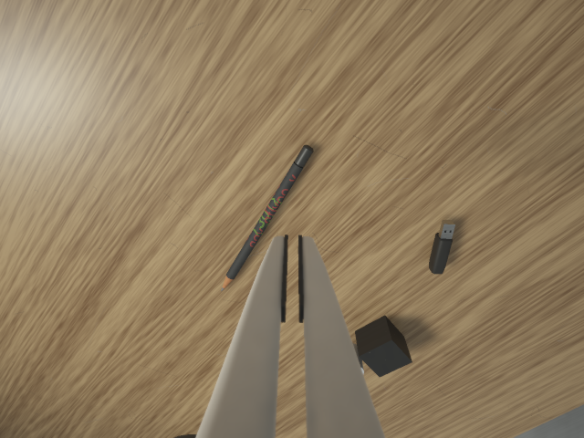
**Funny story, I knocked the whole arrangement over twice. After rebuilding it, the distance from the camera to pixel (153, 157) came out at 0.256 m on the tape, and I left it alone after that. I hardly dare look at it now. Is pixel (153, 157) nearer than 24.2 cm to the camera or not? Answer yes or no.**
No

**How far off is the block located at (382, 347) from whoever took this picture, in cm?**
About 29.4 cm

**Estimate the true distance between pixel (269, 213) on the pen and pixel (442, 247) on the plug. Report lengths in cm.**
About 13.7 cm

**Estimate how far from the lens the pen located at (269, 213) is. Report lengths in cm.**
About 26.4 cm

